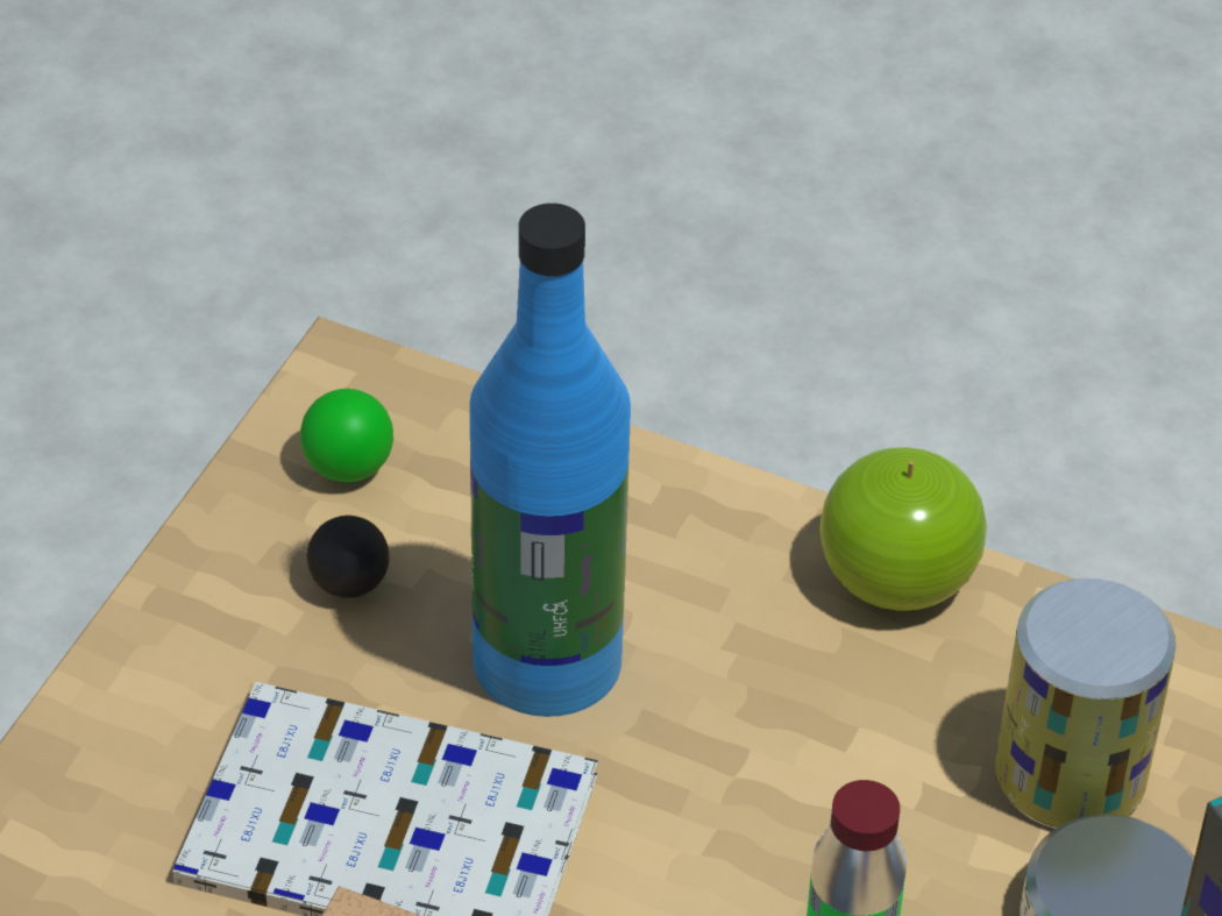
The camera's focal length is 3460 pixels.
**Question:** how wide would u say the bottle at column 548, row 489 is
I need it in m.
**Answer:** It measures about 0.07 m.

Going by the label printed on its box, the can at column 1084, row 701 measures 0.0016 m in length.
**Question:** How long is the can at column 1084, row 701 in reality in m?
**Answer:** That 0.0016 m doesn't fit this picture. I'd estimate 0.12 m.

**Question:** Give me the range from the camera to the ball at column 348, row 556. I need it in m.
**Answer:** 1.77 m or so.

